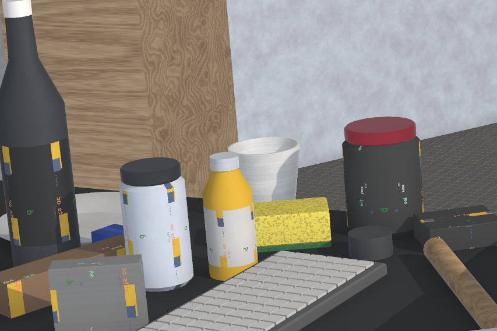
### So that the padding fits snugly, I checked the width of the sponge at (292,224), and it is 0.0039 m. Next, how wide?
I think there's been a mix-up: it looks like 0.08 m, not 0.0039 m.

